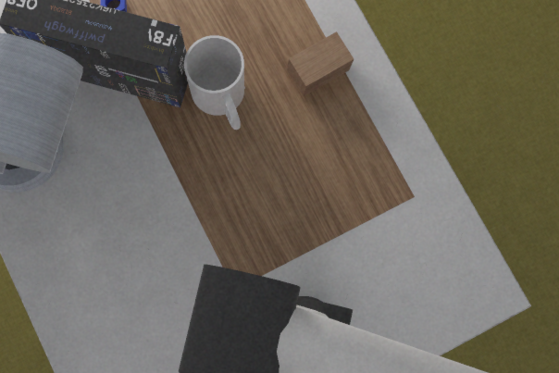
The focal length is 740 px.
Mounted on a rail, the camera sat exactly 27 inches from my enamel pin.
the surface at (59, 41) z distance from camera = 32.1 inches
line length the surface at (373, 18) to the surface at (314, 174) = 36.8 inches
